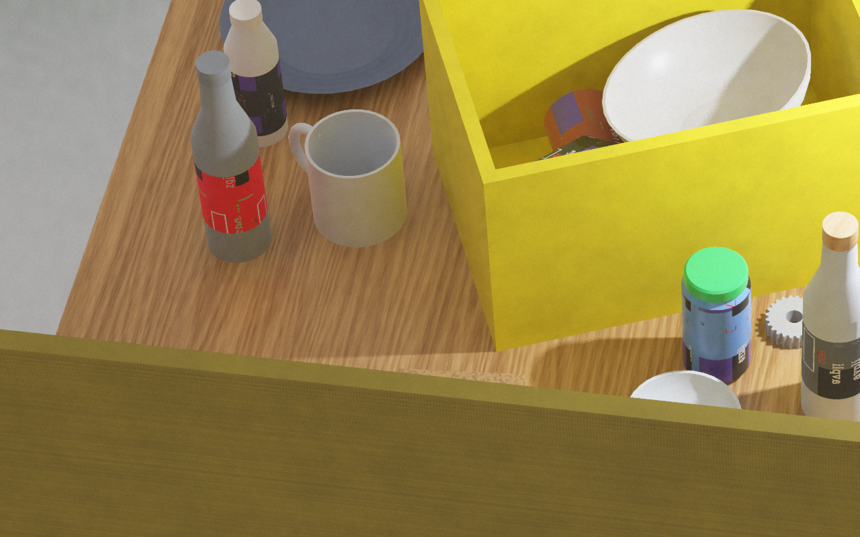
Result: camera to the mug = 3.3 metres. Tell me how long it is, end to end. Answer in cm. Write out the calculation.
Depth = 330.0 cm (your figure)
Endpoints: (336, 112), (374, 244)
Apparent size = √((374 − 336)² + (244 − 112)²) = 137 px
Focal length ≈ 3620 px
Actual size = depth × apparent size ÷ focal length = 330.0 × 137 ÷ 3620 = 12.5 cm
